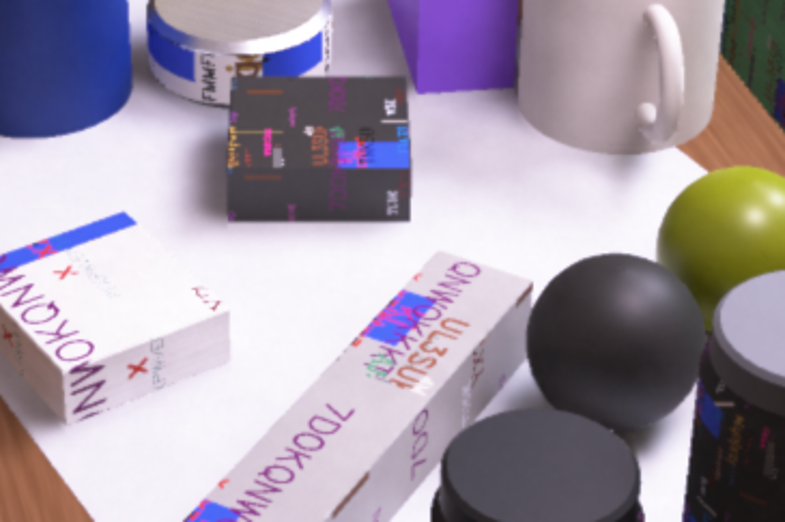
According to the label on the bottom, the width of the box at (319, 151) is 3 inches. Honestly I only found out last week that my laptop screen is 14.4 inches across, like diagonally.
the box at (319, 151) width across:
3 inches
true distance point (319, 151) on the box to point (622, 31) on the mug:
5.5 inches
